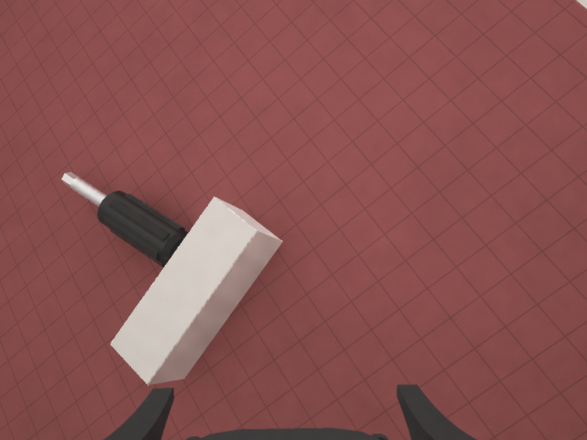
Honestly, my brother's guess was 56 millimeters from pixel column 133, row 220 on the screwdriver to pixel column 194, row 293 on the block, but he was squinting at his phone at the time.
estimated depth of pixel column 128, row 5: 363 millimeters
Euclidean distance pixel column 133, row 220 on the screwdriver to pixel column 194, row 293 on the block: 67 millimeters
